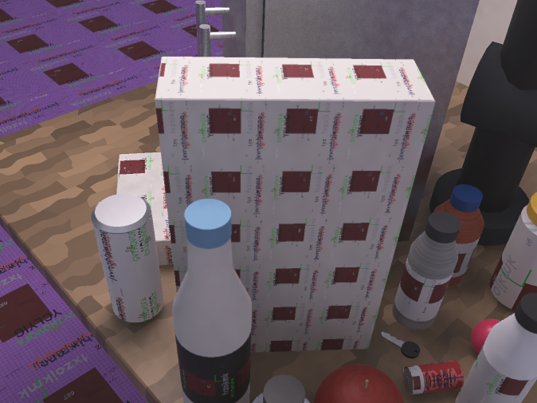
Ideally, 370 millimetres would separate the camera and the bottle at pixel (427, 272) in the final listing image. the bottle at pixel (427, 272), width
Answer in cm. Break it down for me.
Depth ≈ 54.7 cm
Opposite edges: (406, 263), (450, 278)
Size in pixels = √((450 − 406)² + (278 − 263)²) = 46 px
Focal length ≈ 570 px
Real size = depth × size in pixels ÷ focal length = 54.7 × 46 ÷ 570 = 4.4 cm
